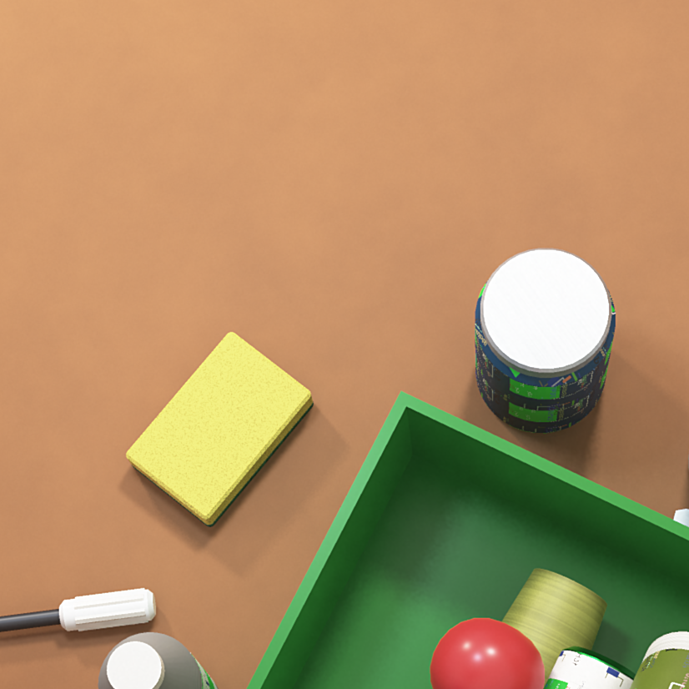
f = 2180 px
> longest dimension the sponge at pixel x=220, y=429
0.11 m
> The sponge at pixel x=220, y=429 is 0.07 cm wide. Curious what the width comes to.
About 0.07 m, going by the photo. Is 0.07 cm a typo?
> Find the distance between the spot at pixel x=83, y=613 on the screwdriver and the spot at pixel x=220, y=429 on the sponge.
0.14 m
